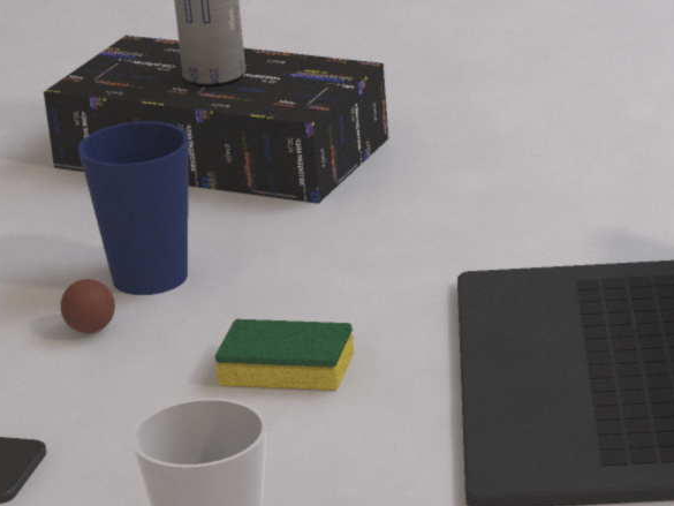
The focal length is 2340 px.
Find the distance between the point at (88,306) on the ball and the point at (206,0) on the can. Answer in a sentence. Between the point at (88,306) on the ball and the point at (206,0) on the can, the distance is 0.33 m.
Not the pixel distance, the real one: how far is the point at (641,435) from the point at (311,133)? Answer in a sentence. Taking depth into account, the point at (641,435) and the point at (311,133) are 0.48 m apart.
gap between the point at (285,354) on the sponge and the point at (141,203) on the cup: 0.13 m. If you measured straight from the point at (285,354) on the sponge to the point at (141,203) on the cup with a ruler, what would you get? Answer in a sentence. The vector from the point at (285,354) on the sponge to the point at (141,203) on the cup has a length of 0.13 m.
